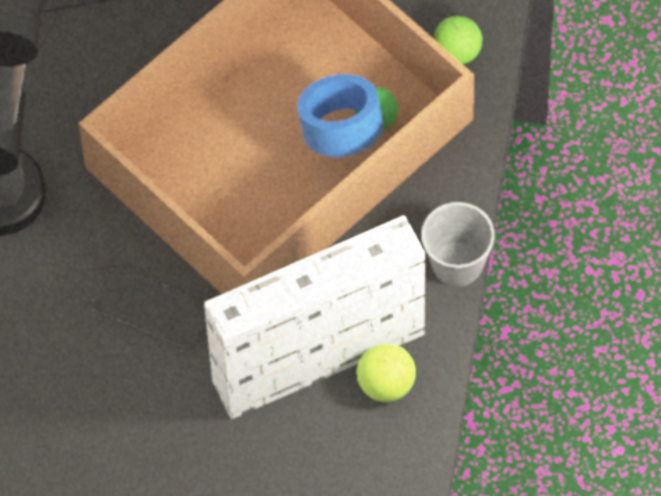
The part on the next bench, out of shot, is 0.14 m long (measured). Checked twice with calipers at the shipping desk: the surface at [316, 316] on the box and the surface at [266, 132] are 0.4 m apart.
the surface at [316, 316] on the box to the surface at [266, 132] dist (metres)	0.4
